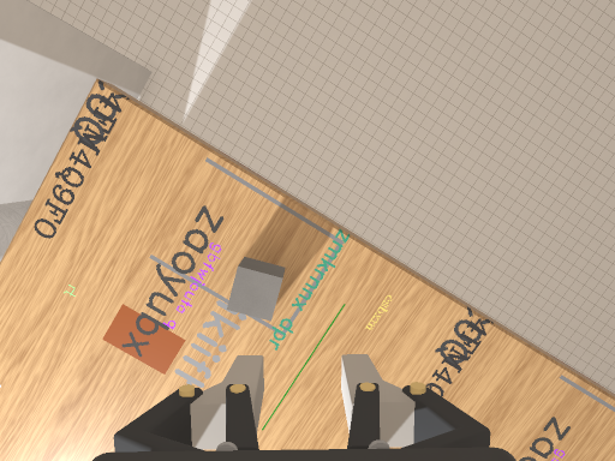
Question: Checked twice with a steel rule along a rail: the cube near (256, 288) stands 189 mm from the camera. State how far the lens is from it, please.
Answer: 189 mm

